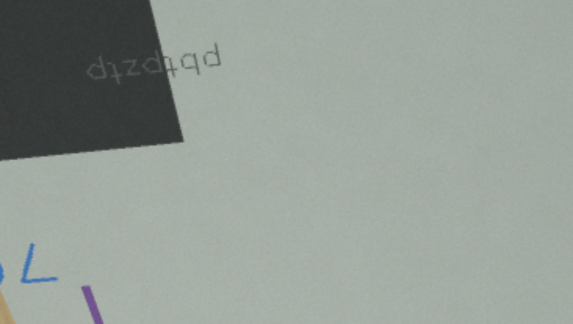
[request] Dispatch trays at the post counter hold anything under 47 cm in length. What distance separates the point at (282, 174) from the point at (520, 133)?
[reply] About 4.3 cm
